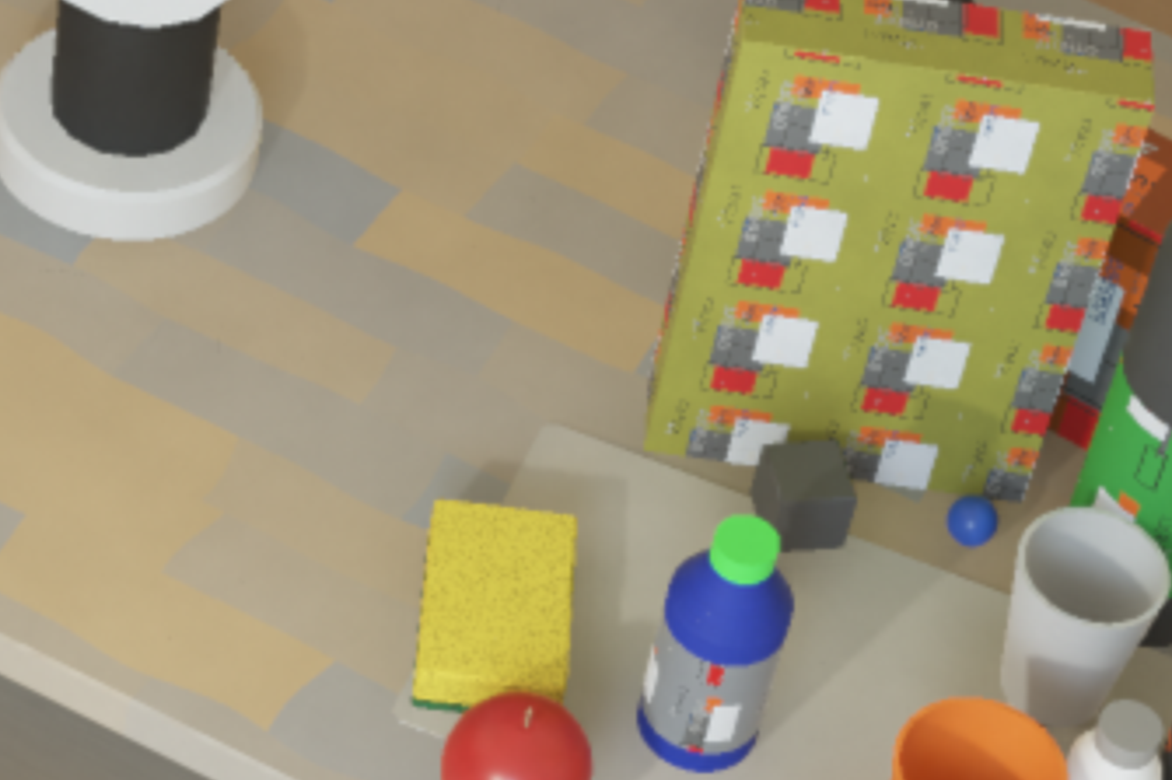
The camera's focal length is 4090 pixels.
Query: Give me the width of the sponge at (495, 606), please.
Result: Around 0.07 meters
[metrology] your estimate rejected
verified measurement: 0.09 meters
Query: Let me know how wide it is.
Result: 0.09 meters
